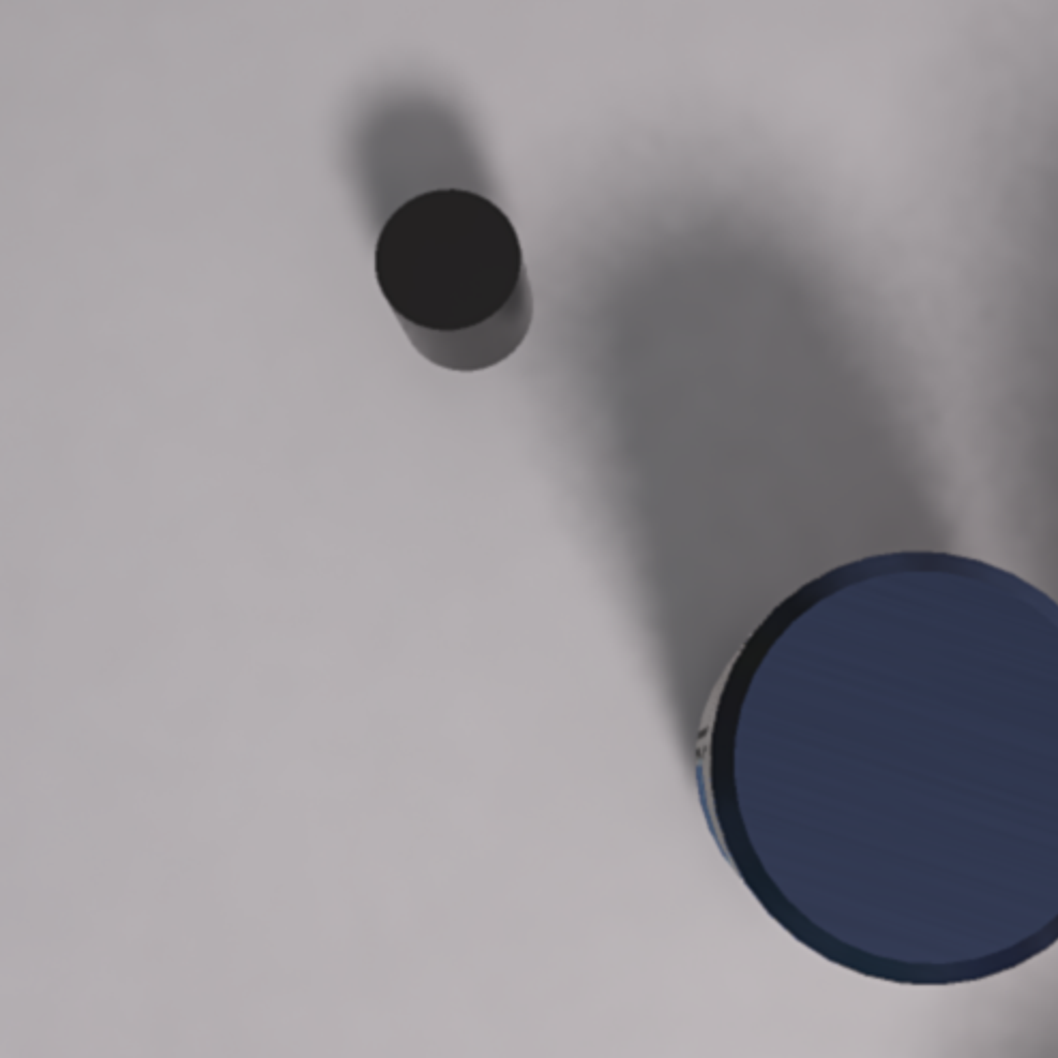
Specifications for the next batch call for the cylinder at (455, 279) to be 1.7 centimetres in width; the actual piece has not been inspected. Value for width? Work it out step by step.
Distance ≈ 39.6 cm
Edge pixels: (389, 302), (521, 258)
Apparent span = sqrt((521 - 389)^2 + (302 - 258)^2) = 139 px
Focal length ≈ 1810 px
True span = distance * apparent span / focal length = 39.6 * 139 / 1810 = 3.0 cm
